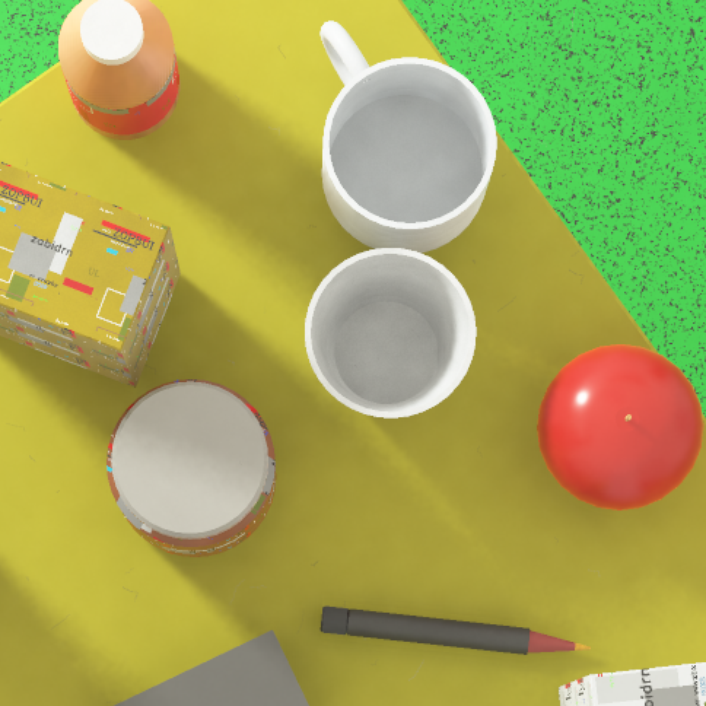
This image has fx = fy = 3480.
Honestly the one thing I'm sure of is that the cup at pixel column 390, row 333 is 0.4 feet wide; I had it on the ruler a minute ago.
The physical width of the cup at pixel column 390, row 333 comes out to 0.4 feet.
